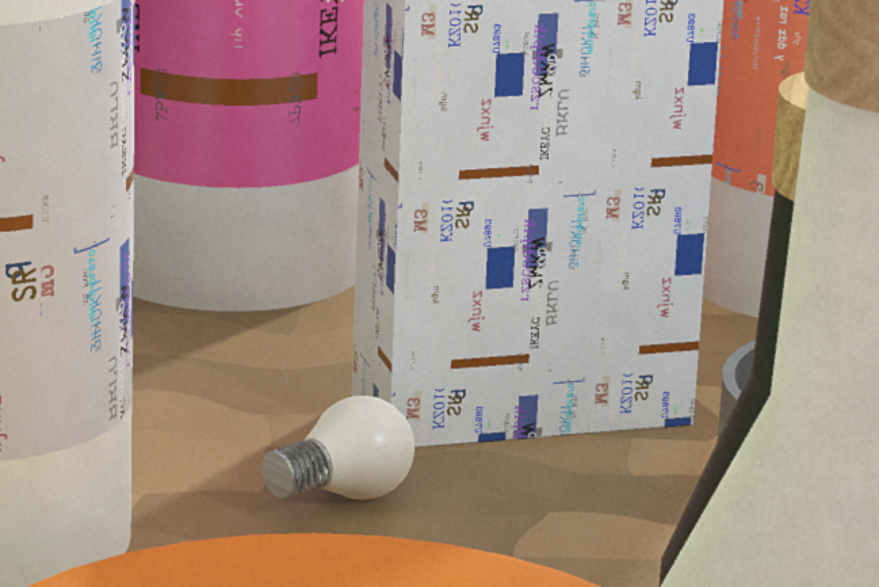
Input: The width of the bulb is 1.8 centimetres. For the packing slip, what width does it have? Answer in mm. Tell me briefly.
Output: 18 mm wide.
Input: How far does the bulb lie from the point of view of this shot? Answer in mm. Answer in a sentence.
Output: That's 779 mm.
